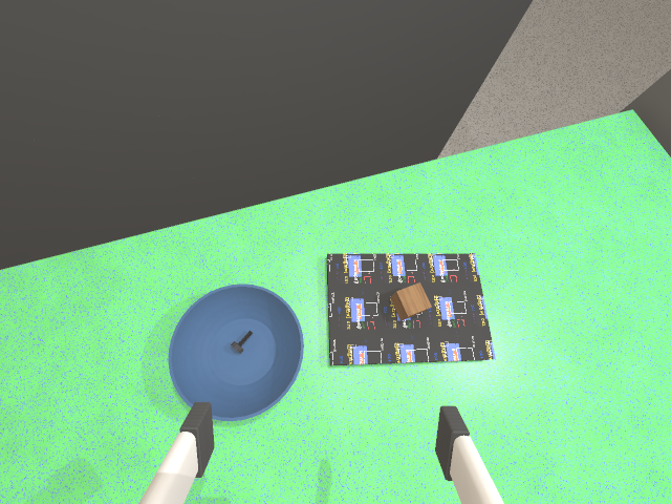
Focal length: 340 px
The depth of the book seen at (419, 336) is 15 in.
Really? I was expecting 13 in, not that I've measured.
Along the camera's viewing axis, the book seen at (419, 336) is 15 in out.
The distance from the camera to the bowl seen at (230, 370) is 14 in.
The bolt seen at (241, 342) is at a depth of 15 in.
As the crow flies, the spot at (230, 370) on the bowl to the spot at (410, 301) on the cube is 8 in.
